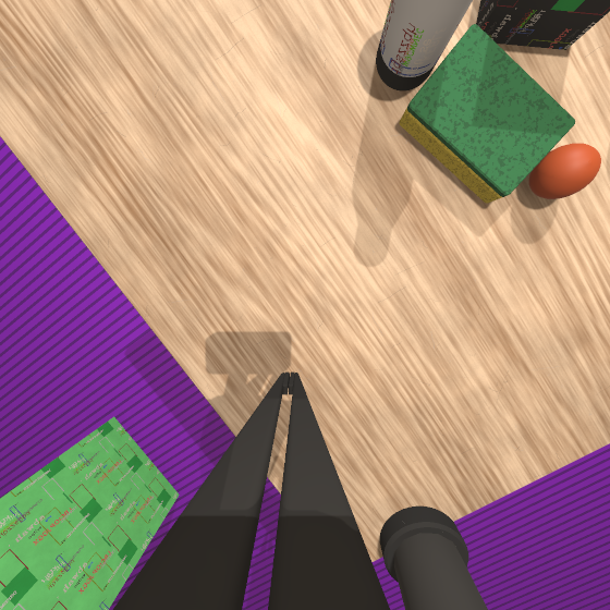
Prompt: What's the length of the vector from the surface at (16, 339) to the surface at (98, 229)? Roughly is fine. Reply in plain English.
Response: Around 68 inches.

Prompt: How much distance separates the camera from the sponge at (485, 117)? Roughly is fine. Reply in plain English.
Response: It's roughly 7 inches from the lens.

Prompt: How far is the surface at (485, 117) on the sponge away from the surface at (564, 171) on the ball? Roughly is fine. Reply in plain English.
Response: Around 3 inches, point to point.

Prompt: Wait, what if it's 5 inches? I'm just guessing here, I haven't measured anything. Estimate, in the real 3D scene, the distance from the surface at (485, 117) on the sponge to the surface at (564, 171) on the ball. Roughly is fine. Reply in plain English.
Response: Around 3 inches.

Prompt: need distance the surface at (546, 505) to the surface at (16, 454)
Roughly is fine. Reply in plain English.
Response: 117 inches

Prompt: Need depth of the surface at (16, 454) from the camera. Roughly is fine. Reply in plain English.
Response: Its depth is about 55 inches.

